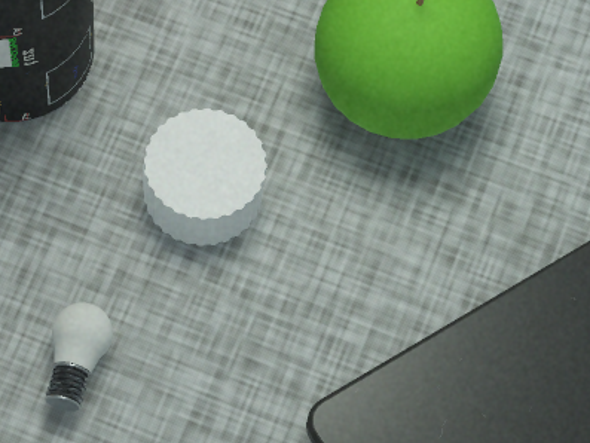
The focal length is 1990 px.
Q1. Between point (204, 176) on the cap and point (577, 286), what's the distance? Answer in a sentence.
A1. Between point (204, 176) on the cap and point (577, 286), the distance is 0.145 m.

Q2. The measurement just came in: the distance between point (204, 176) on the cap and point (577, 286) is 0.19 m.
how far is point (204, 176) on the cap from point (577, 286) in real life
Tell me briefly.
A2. Straight-line distance, point (204, 176) on the cap to point (577, 286): 0.19 m.

